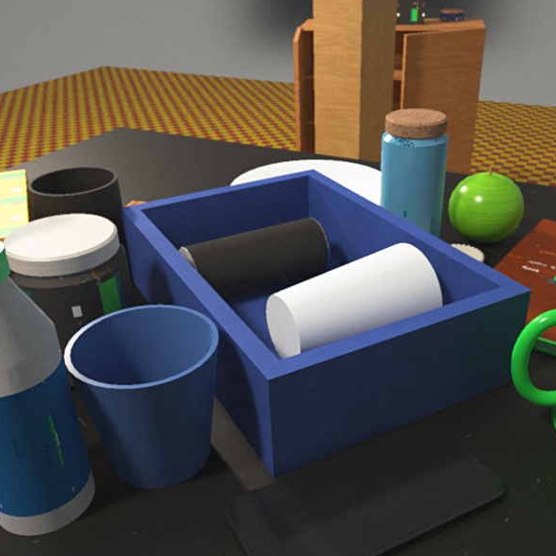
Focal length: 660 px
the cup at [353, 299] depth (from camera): 46 cm
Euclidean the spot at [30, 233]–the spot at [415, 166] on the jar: 34 cm
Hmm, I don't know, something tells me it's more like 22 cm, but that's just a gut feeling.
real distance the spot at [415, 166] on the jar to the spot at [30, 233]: 34 cm
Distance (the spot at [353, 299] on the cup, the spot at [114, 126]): 433 cm
